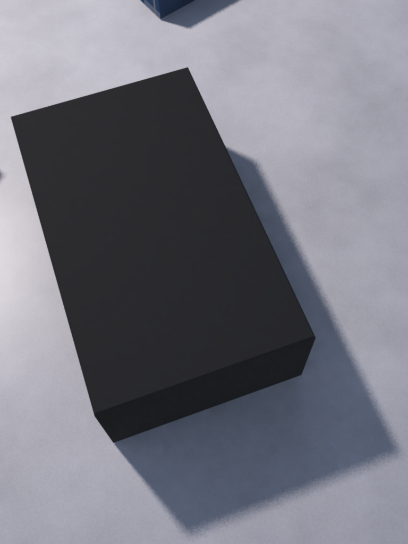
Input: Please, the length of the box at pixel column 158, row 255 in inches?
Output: Around 6.3 inches, longest side.
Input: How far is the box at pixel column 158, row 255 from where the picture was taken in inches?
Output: It's roughly 10.4 inches from the lens.
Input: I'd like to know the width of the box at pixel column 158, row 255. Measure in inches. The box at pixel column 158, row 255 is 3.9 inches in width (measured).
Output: 3.9 inches wide.
